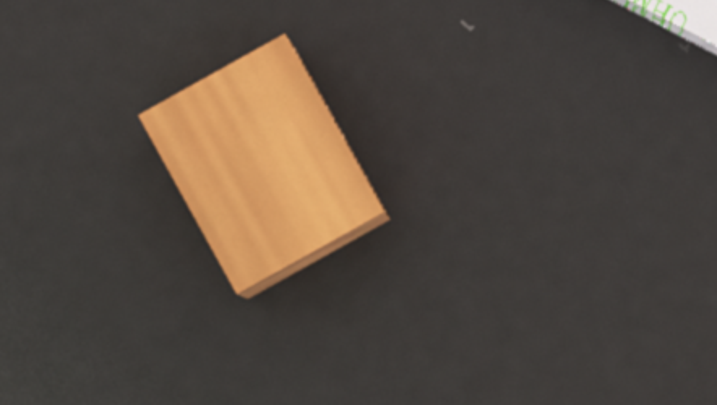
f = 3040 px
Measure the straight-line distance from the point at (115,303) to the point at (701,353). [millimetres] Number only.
112
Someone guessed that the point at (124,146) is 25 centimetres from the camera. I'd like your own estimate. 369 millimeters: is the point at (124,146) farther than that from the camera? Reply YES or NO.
YES.
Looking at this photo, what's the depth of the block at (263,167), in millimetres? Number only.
564
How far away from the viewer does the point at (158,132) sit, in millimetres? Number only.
566
